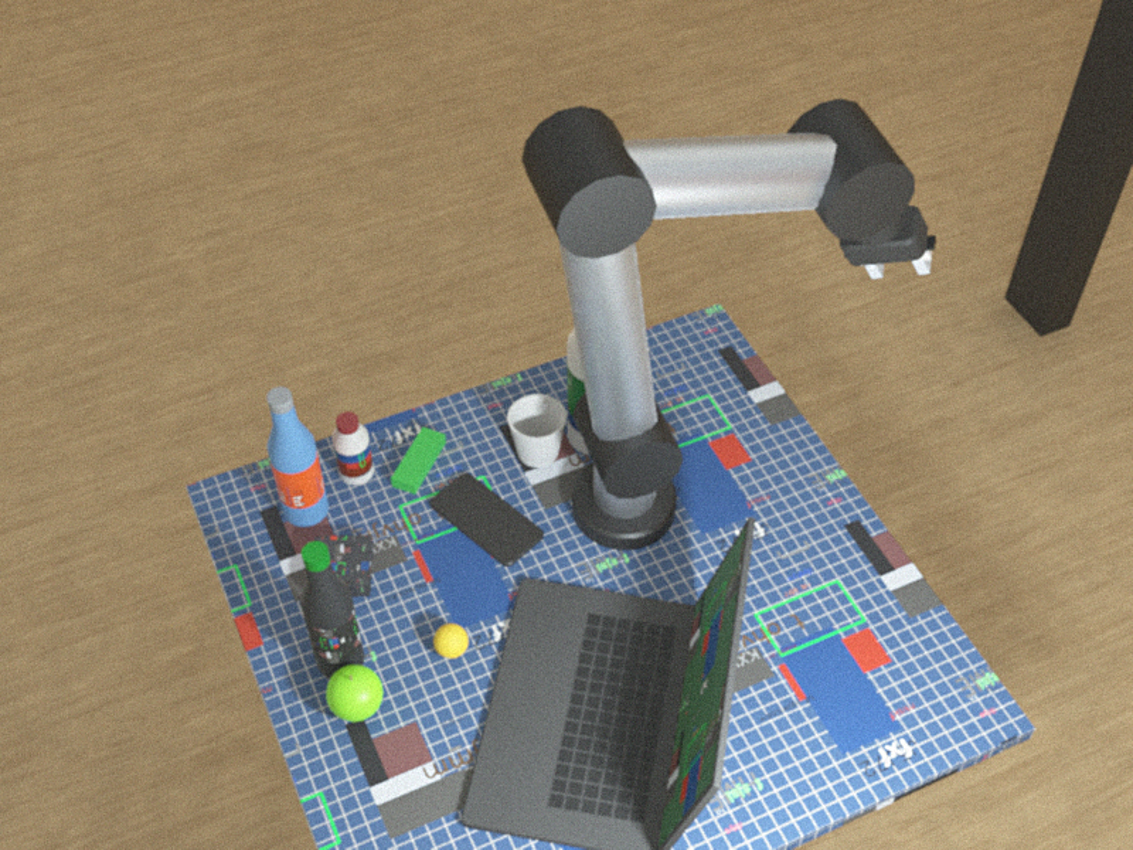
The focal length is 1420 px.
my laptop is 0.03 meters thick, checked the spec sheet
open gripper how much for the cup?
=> 0.07 meters
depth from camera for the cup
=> 1.98 meters
